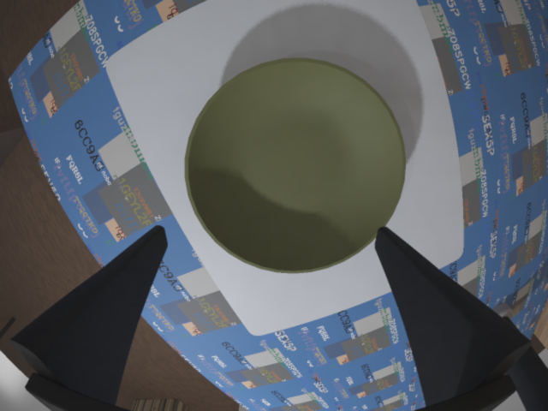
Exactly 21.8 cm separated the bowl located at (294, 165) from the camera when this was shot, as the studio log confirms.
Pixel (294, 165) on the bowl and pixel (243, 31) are 12.2 cm apart.
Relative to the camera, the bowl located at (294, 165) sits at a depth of 21.8 cm.
